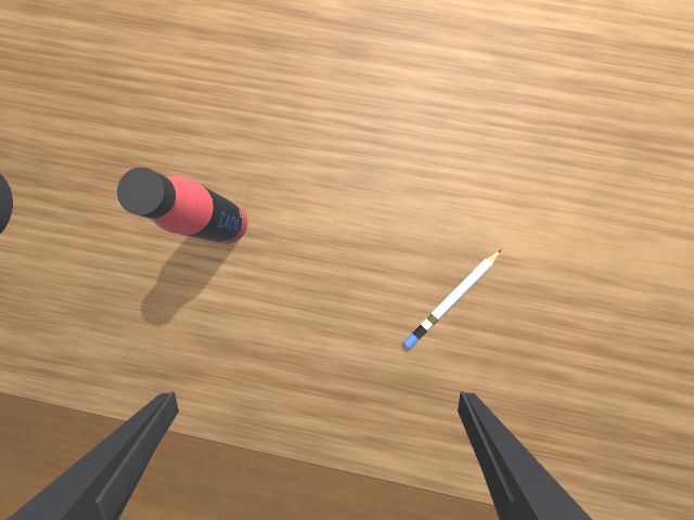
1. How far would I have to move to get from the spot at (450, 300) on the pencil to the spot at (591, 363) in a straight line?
About 15 centimeters.
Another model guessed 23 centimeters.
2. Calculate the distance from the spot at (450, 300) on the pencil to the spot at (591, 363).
15 centimeters or so.
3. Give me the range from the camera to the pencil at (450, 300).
The camera is 31.7 centimeters from the pencil at (450, 300).
